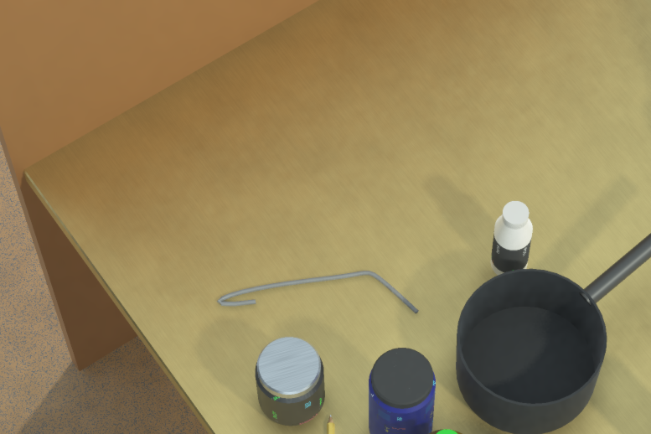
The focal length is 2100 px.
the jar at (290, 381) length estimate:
0.11m
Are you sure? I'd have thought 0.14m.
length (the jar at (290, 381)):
0.11m
